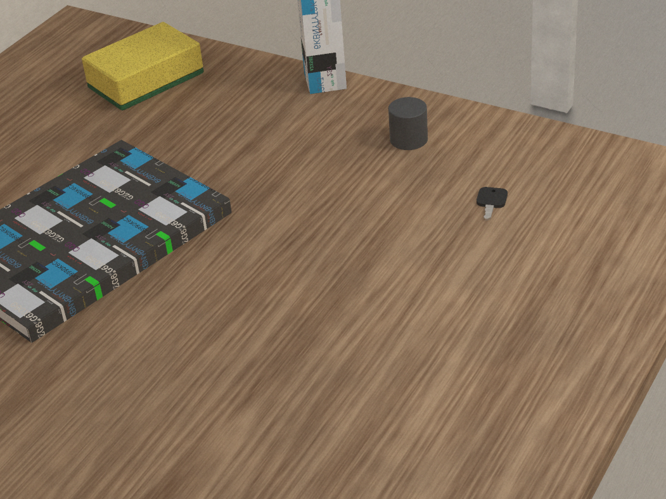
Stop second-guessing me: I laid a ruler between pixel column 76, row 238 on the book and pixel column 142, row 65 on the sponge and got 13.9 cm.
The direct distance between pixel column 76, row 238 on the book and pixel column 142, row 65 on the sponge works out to 13.9 cm.
